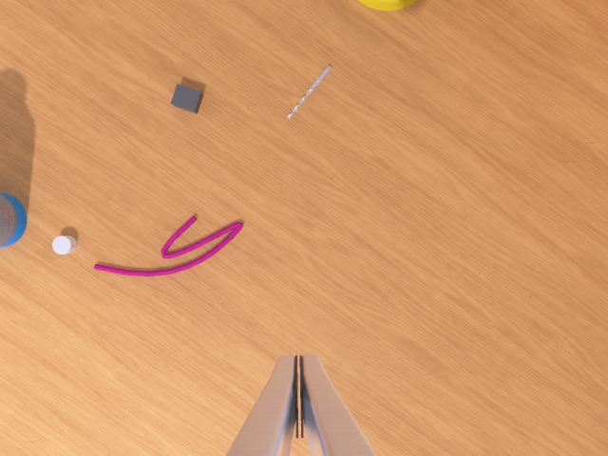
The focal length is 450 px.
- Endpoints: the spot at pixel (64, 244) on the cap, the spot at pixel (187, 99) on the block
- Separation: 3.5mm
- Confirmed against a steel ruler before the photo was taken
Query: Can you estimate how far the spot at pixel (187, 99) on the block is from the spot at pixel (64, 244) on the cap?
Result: I think there's been a mix-up: it looks like 175mm, not 3.5mm.
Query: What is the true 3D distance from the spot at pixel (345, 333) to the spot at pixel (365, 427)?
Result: 92mm
